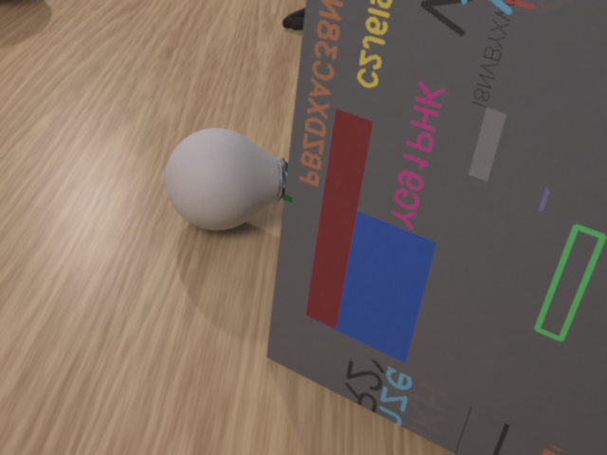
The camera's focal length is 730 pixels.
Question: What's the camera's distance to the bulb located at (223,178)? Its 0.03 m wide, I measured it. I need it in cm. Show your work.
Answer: Actual size ≈ 3.0 cm (as stated)
Endpoints: (170, 155), (267, 205)
Size in pixels = √((267 − 170)² + (205 − 155)²) = 109 px
Distance from the camera = focal length × actual size ÷ size in pixels = 730 × 3.0 ÷ 109 = 20.1 cm
